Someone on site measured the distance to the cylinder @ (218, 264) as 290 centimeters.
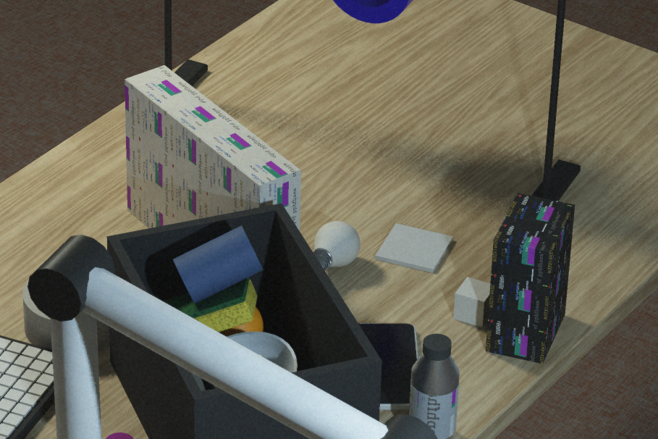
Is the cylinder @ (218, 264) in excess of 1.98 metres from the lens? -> Yes.
